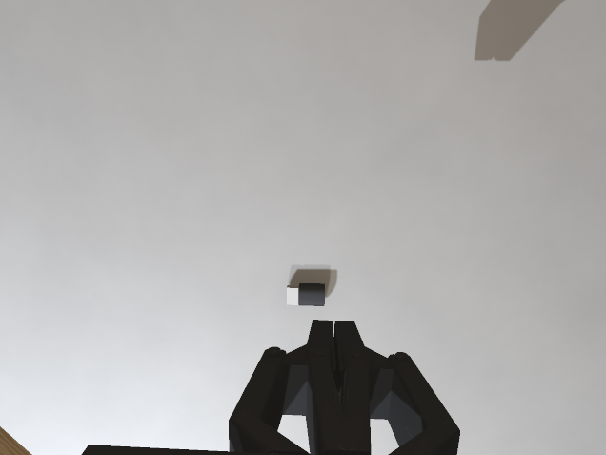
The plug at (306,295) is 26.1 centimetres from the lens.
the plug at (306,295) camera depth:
26.1 centimetres
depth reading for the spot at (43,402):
30.3 centimetres
